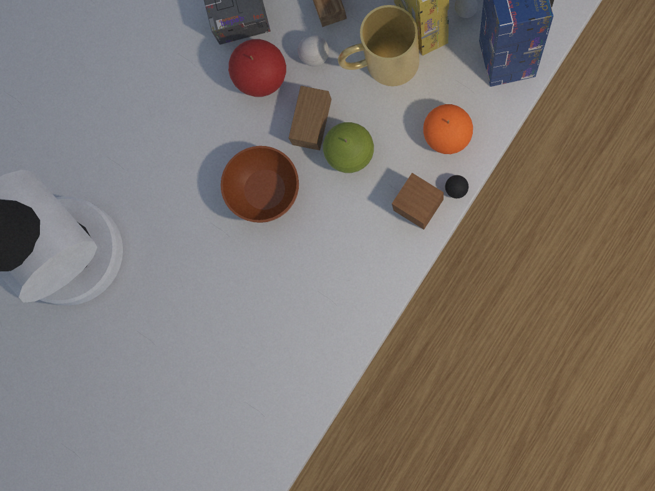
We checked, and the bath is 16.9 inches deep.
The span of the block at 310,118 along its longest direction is 3.2 inches.
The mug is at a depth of 54.2 inches.
